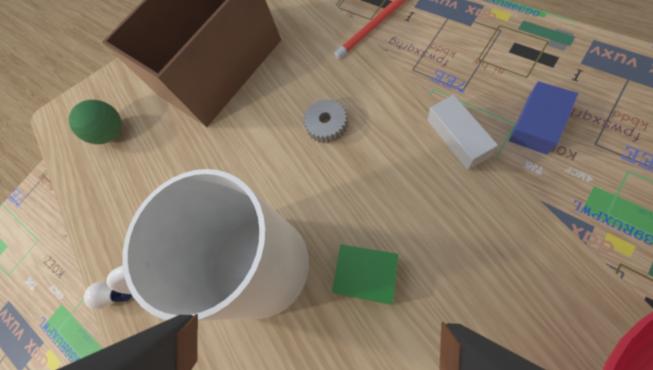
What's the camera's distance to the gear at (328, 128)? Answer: It's roughly 0.306 meters from the lens.
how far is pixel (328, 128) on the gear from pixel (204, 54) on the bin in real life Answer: I'd say 0.124 meters.
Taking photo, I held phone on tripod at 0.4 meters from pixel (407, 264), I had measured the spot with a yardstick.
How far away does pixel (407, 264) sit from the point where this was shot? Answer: Using the given value, 0.4 meters.
